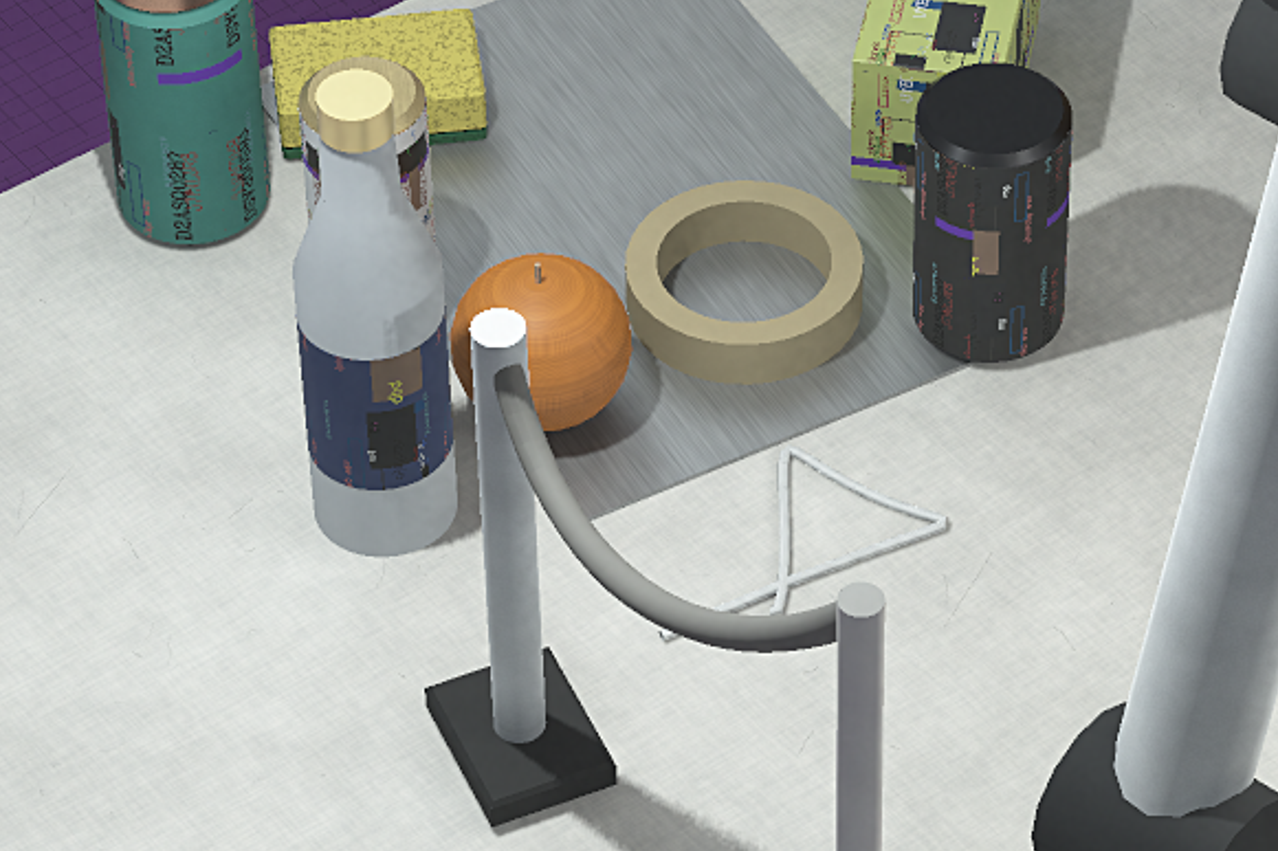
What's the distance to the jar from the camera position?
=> ~2.33 m
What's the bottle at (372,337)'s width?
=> ~0.06 m
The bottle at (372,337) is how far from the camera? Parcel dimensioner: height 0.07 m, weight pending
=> ~2.18 m
